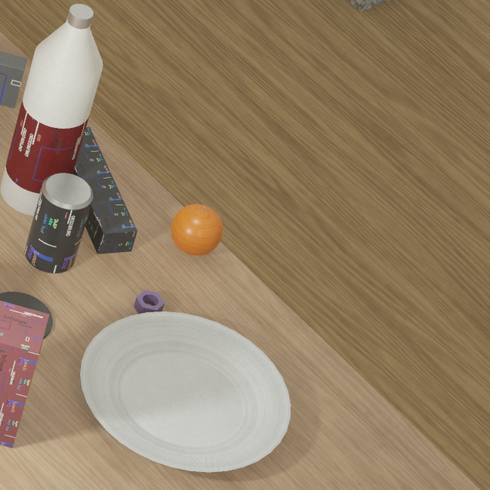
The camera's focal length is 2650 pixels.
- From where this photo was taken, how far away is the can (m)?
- 3.32 meters
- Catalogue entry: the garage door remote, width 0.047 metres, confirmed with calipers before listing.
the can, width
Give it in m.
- 0.06 meters
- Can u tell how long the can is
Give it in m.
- 0.13 meters
